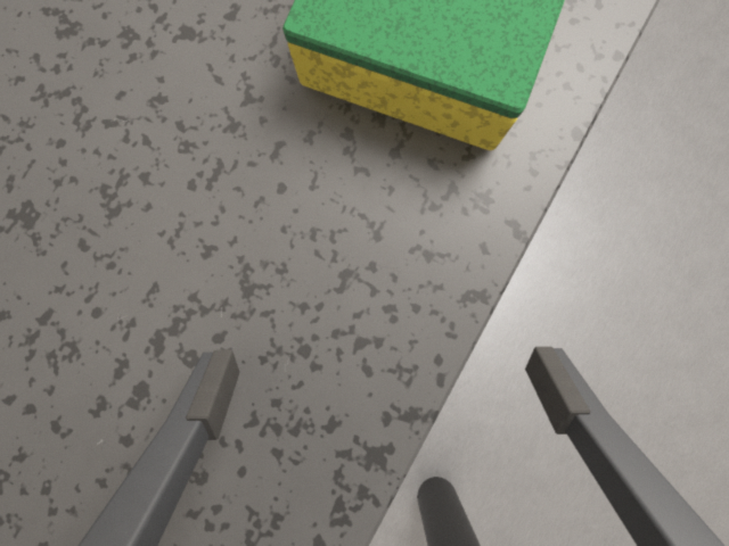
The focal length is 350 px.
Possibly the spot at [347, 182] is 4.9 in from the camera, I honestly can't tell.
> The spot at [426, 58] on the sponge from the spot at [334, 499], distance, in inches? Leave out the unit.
6.6
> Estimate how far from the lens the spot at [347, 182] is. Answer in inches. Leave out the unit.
5.9
